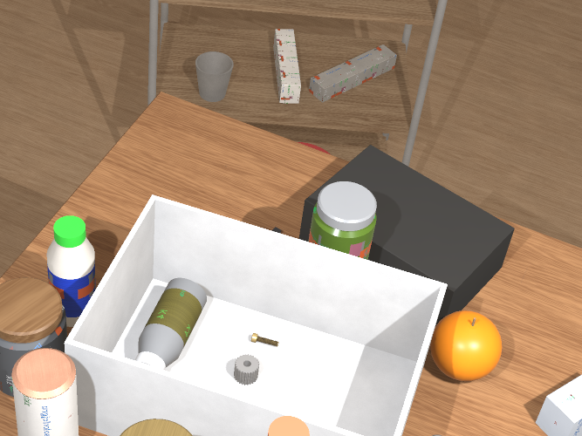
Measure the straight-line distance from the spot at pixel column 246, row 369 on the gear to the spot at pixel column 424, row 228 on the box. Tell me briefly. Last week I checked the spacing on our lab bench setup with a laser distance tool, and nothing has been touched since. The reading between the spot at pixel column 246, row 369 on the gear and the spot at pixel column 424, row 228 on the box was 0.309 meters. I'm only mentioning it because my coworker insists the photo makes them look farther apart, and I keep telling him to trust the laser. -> You said it's 0.309 meters.
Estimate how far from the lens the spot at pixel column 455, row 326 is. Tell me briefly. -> 1.466 meters.
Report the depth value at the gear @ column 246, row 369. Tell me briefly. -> 1.451 meters from the camera.
